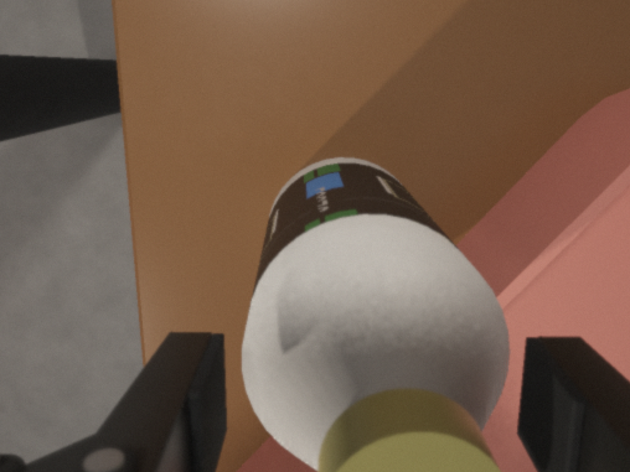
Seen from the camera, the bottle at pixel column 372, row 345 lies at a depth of 117 mm.
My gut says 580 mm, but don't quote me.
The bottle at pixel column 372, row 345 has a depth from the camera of 117 mm.
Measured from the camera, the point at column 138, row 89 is 244 mm away.
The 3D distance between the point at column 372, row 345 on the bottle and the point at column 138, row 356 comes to 1177 mm.
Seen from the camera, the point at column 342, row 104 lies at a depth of 247 mm.
